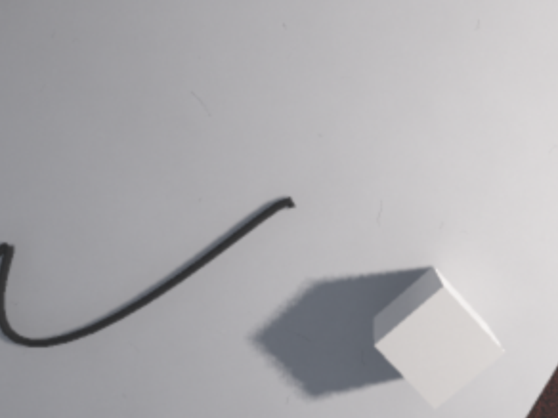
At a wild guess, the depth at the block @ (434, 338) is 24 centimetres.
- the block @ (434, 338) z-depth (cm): 24.7
